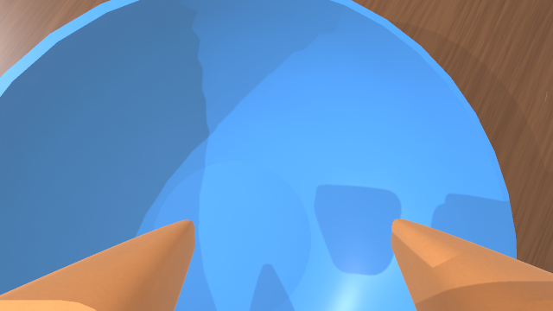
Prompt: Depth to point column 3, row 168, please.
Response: 12.8cm

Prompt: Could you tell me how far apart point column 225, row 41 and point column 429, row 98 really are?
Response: 8.7cm

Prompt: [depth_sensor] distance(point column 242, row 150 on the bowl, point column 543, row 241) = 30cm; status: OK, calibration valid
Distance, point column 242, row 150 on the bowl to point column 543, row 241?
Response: 30cm

